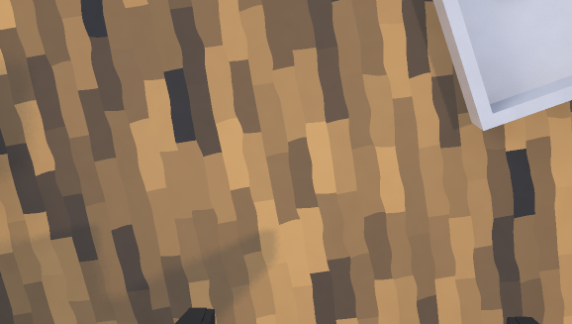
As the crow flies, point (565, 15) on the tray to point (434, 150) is 0.077 m.
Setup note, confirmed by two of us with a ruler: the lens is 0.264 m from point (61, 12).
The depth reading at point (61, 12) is 0.264 m.
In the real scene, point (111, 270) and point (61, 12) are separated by 0.118 m, point to point.
